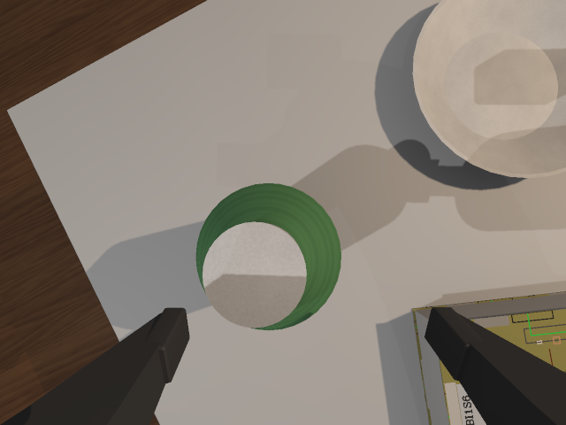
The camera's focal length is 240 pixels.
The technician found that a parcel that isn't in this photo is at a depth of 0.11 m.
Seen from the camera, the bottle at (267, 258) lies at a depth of 0.07 m.
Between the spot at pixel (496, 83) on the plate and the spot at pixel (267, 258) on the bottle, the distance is 0.28 m.
